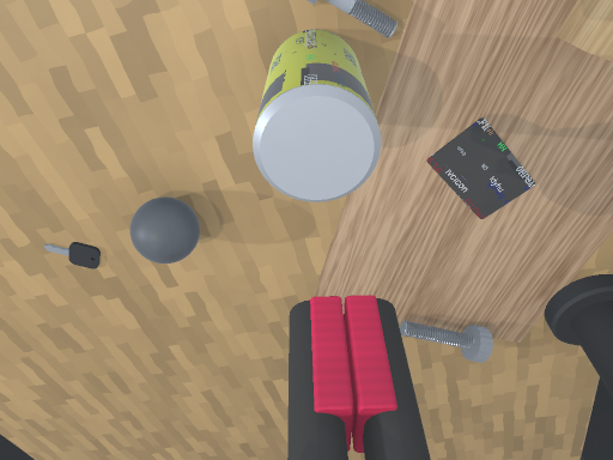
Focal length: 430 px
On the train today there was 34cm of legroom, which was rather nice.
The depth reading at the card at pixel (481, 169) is 36cm.
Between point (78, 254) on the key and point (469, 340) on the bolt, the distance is 41cm.
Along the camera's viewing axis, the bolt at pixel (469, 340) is 46cm out.
